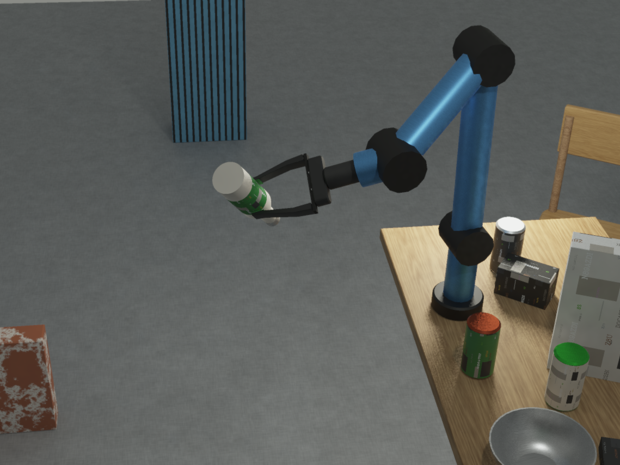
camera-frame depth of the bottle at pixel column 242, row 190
1.79 metres

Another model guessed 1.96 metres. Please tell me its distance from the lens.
1.79 metres

